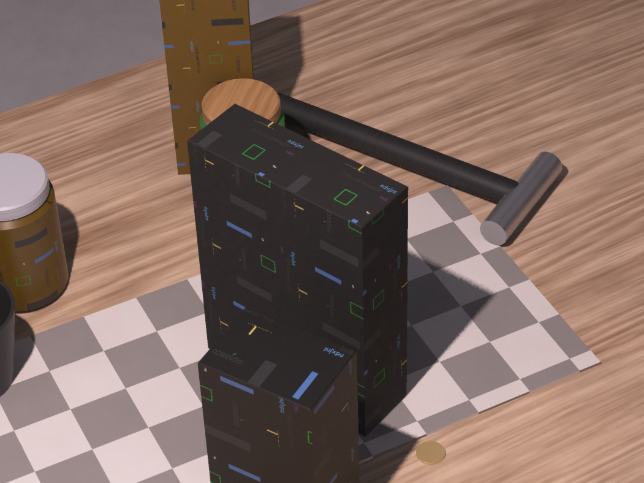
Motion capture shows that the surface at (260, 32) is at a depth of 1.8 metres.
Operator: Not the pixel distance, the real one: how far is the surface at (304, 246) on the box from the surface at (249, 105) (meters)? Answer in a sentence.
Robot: I get 0.27 metres.
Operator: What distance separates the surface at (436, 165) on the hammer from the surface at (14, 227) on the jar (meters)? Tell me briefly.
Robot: Straight line: 0.39 metres.
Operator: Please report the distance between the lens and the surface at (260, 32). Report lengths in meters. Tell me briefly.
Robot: 1.8 metres.
